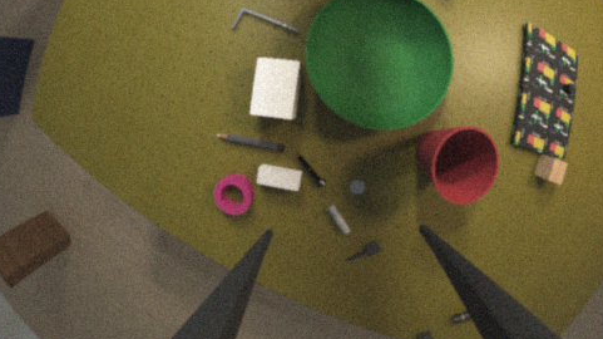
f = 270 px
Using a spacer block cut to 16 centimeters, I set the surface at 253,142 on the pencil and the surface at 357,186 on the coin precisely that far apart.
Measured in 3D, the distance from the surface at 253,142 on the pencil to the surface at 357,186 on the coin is 16 centimeters.
